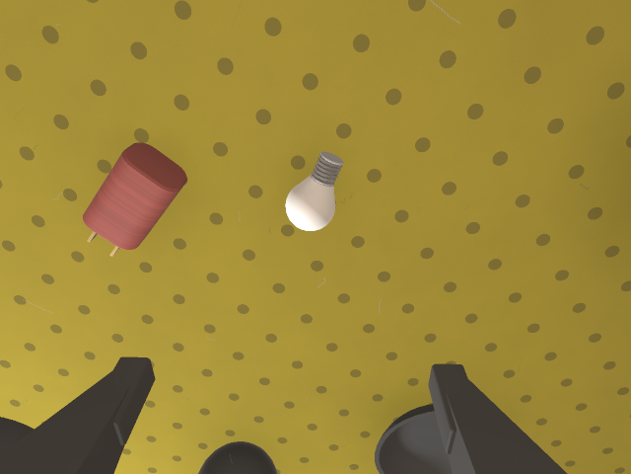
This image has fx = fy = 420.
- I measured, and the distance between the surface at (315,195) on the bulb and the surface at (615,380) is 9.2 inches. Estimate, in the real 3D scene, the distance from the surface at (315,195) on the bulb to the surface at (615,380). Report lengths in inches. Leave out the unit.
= 9.2
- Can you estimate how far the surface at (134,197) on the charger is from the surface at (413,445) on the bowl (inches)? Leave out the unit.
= 9.9
